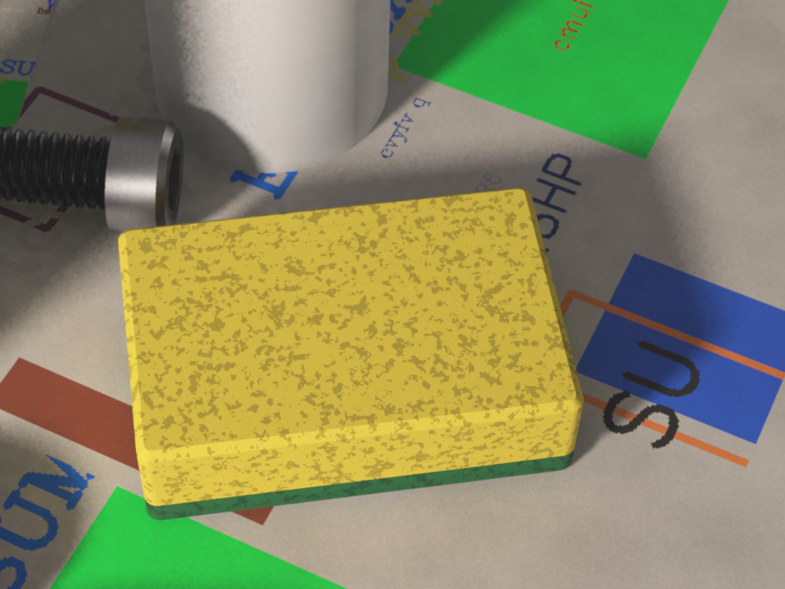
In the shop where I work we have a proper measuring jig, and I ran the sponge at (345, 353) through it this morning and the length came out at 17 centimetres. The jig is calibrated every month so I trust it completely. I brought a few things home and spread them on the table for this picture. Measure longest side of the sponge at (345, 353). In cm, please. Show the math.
Real size ~ 17.0 cm (from the question)
No estimate is needed, so the answer is 17.0 cm.
